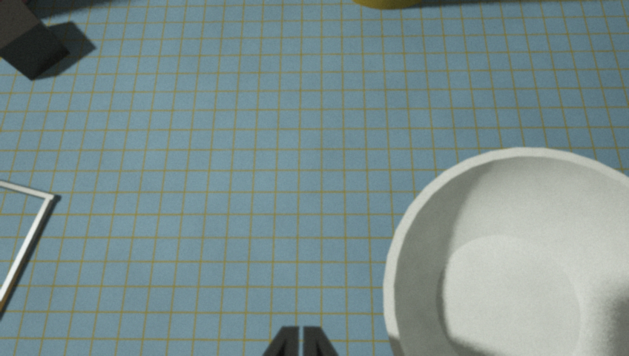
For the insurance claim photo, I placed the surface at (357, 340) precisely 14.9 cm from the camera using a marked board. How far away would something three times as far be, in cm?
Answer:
44.7 cm
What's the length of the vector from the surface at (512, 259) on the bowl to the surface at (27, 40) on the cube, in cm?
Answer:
Roughly 21.8 cm
